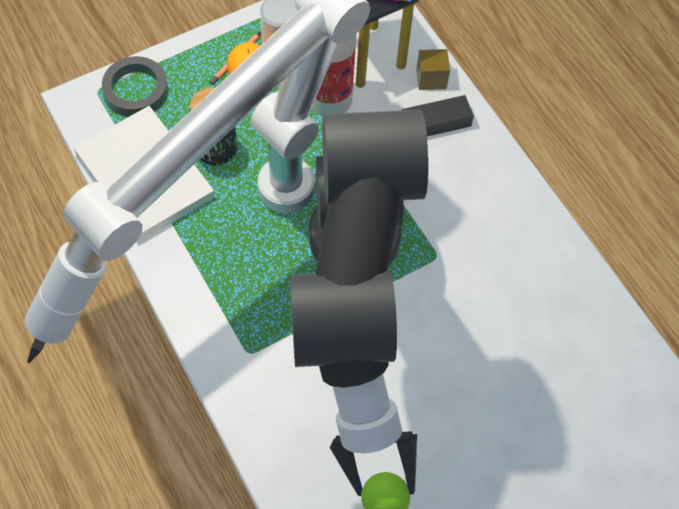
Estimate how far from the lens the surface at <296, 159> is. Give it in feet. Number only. 5.5
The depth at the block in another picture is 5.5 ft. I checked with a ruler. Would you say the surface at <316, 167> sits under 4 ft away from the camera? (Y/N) N
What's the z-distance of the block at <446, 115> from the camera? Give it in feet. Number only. 6
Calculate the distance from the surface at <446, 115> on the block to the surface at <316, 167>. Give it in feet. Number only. 1
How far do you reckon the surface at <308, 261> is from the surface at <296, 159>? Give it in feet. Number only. 0.5
